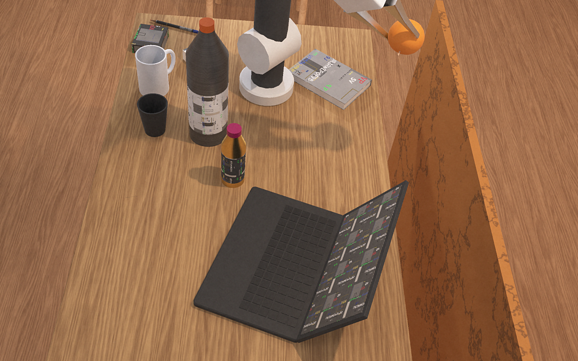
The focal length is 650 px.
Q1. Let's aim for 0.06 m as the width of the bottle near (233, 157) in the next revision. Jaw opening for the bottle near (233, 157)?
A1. Approximately 0.05 m

